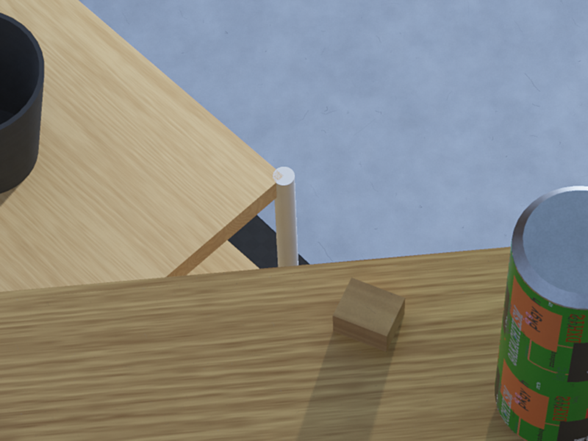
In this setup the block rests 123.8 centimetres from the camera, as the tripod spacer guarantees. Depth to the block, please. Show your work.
Distance from the camera = 123.8 cm (given)
No estimate is needed, so the answer is 123.8 cm.
